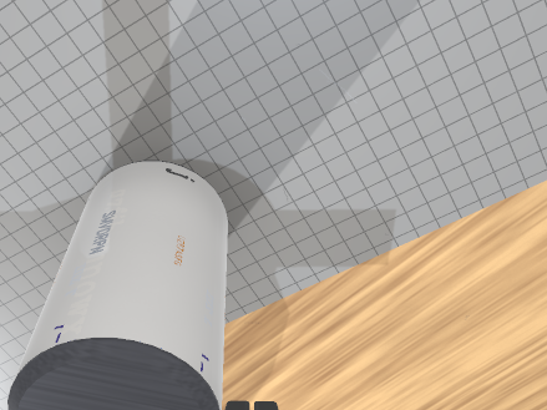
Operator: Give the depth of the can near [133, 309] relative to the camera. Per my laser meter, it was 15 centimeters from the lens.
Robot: Depth: 15 centimeters.
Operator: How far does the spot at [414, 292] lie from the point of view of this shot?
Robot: 25.6 centimeters from the camera.
